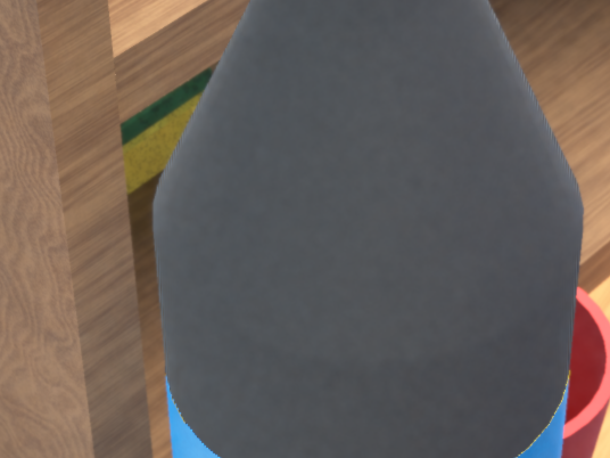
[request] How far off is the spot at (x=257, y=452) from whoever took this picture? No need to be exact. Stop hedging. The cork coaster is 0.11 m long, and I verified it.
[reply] Seen from the camera, the spot at (x=257, y=452) lies at a depth of 0.37 m.
